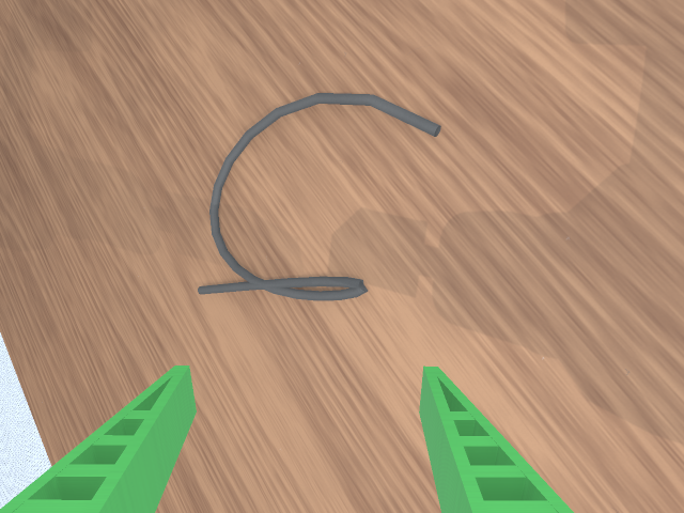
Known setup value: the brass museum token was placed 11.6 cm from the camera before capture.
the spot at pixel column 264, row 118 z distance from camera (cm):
23
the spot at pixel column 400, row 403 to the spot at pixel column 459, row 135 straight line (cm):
12.8
